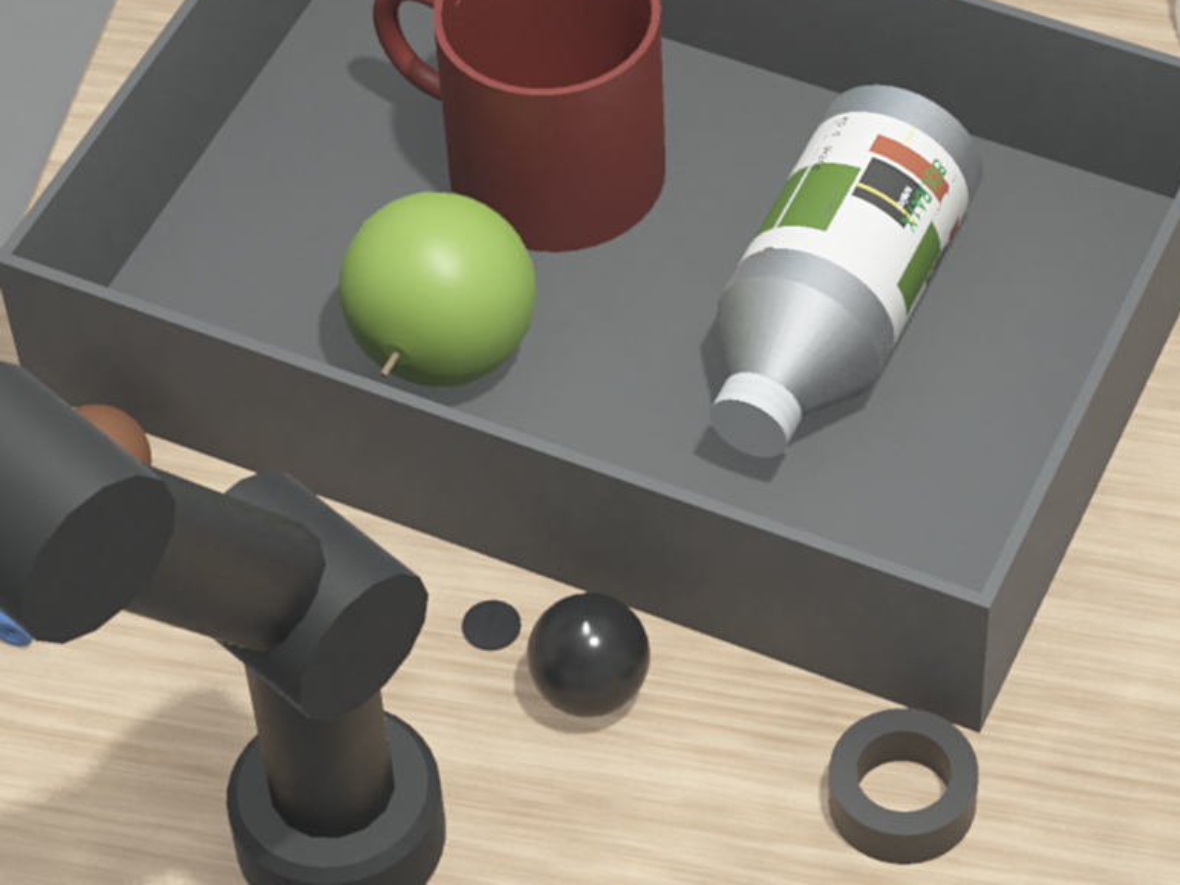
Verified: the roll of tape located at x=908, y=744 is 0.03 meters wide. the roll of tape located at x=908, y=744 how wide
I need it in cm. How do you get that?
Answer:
Actual size: about 3.0 cm (given)
No estimate is needed, so the answer is 3.0 cm.
